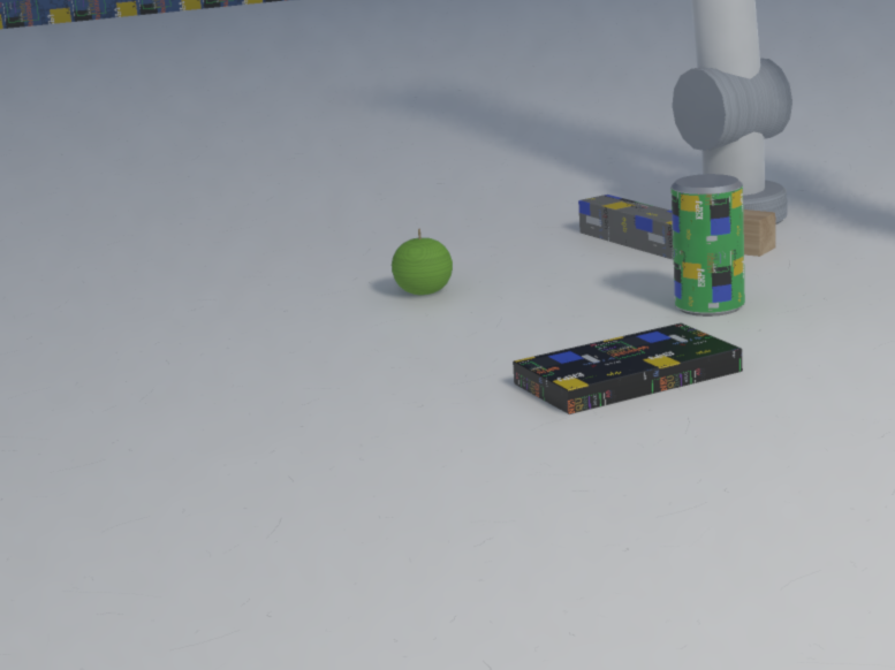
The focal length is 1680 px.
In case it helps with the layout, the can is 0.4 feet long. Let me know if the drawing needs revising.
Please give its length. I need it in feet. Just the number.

0.4

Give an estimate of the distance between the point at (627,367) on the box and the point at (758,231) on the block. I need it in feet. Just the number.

1.3

